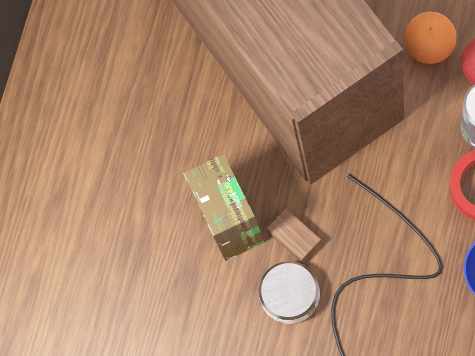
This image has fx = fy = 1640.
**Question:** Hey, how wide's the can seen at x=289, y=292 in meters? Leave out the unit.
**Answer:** 0.08

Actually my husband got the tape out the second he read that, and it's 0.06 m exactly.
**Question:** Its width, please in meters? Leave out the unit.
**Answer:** 0.06

